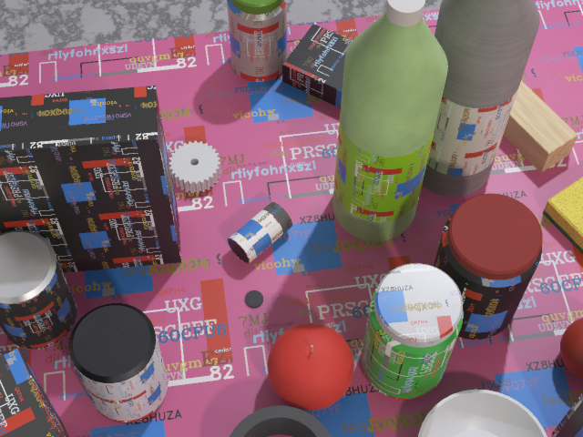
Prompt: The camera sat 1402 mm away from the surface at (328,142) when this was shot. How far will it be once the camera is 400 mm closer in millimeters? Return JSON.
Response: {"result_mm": 1002}

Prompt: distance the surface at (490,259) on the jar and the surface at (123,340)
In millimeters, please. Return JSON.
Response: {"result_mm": 422}

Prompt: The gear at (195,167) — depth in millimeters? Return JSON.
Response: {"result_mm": 1348}

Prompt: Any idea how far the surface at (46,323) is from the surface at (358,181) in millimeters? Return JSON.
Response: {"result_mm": 419}

